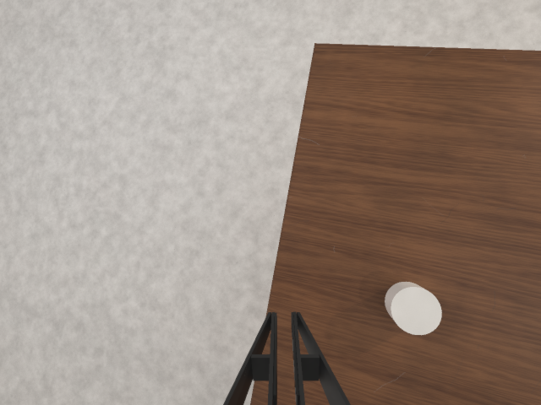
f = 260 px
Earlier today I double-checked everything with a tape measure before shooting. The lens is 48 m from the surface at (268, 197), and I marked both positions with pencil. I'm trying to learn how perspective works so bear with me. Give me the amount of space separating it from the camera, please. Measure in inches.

I think there's been a mix-up: it looks like 48.4 inches, not 48 m.

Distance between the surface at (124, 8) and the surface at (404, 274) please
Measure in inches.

78.5 inches.

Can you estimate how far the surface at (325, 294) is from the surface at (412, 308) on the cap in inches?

2.8 inches.

